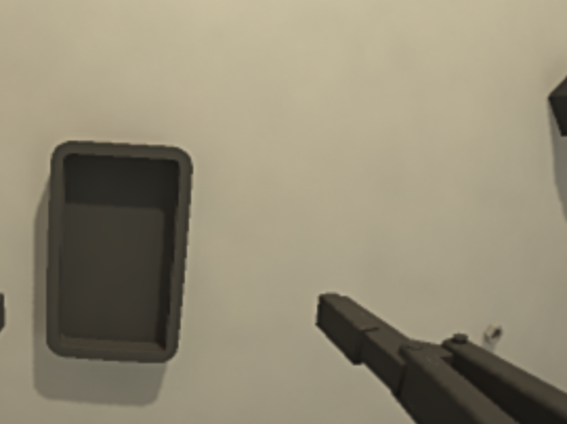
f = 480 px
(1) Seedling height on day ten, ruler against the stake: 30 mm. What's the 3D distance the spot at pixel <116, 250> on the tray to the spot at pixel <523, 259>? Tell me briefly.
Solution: The distance is about 280 mm.
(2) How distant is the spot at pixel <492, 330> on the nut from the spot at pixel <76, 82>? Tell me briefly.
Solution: About 314 mm, straight-line.
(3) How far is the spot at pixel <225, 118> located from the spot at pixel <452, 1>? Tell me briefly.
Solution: Straight line: 168 mm.
